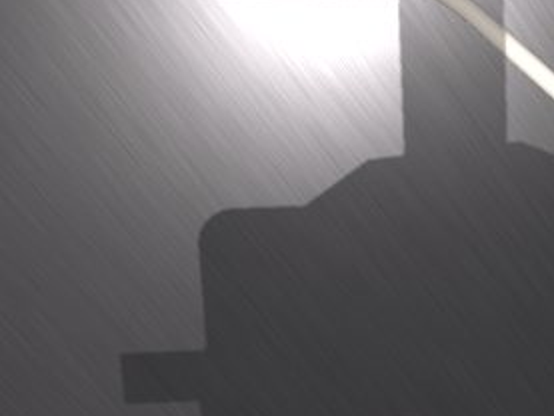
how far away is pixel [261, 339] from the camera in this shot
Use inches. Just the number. 7.1
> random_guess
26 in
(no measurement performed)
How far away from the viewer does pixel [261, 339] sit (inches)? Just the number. 7.1
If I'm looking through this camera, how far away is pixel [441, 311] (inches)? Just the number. 6.9
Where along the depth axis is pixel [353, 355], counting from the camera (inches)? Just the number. 7.1
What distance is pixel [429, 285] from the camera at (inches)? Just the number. 6.8
